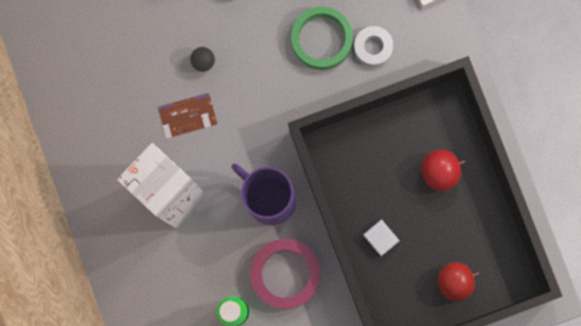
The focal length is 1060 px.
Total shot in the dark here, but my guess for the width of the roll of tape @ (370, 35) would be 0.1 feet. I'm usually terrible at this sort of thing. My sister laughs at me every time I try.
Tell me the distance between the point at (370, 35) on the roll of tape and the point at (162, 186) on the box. 1.5 feet
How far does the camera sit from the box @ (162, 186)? 4.9 feet
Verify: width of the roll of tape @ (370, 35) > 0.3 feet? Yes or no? no
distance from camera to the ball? 5.5 feet
